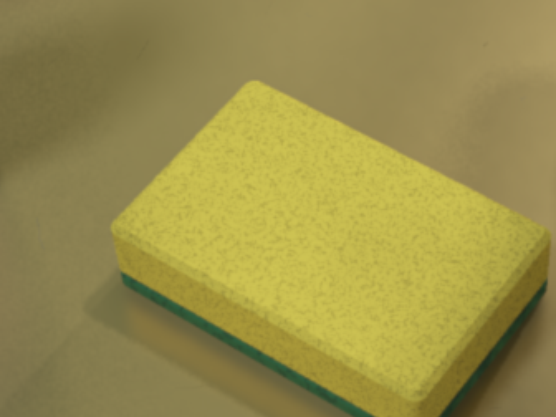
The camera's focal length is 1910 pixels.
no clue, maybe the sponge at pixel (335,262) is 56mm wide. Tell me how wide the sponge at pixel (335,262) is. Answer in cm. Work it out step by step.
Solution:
Depth ≈ 54.0 cm
Opposite edges: (266, 367), (391, 149)
Apparent size = sqrt((391 - 266)^2 + (367 - 149)^2) = 251 px
Actual size = depth * apparent size / focal length = 54.0 * 251 / 1910 = 7.1 cm
